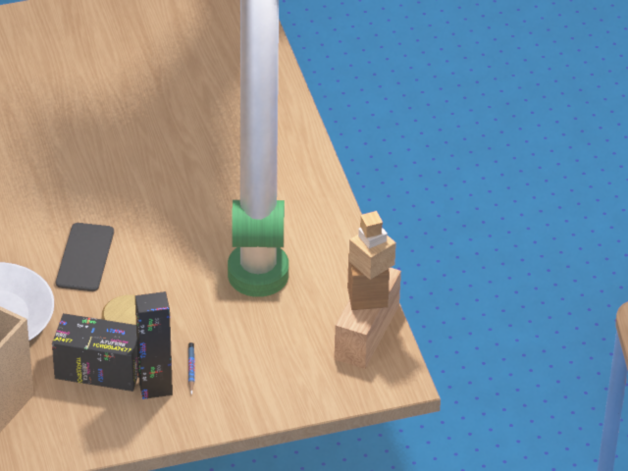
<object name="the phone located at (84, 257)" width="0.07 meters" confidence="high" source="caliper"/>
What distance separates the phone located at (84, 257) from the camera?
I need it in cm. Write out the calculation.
True span ≈ 7.0 cm (your figure)
Edge pixels: (64, 251), (105, 262)
Span in the image = √((105 − 64)² + (262 − 251)²) = 42 px
Focal length ≈ 2680 px
Depth = focal length × true span / span in the image = 2680 × 7.0 / 42 = 446.7 cm
